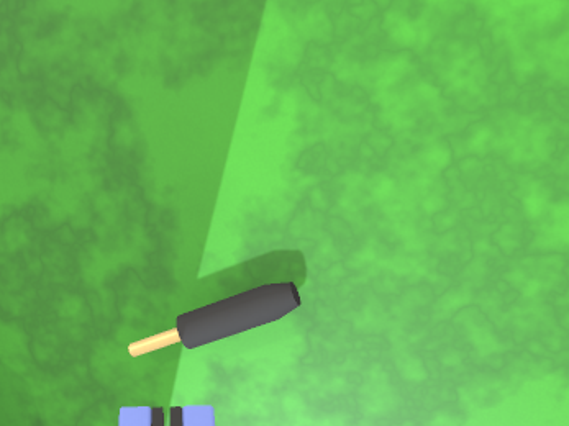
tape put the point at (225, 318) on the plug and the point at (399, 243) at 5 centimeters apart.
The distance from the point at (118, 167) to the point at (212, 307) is 5 centimeters.
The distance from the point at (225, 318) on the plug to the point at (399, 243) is 5 centimeters.
